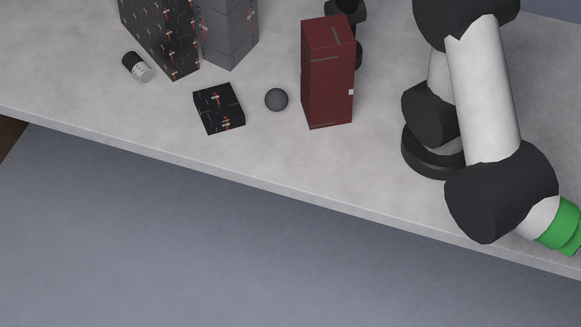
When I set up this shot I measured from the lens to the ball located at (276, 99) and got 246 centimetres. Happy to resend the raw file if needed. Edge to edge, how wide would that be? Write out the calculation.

Depth = 246.0 cm (from the question)
Endpoints: (264, 100), (288, 100)
Span in the image = 288 - 264 = 24 px
Focal length ≈ 1020 px
Actual span = depth × span in the image / focal length = 246.0 × 24 / 1020 = 5.8 cm
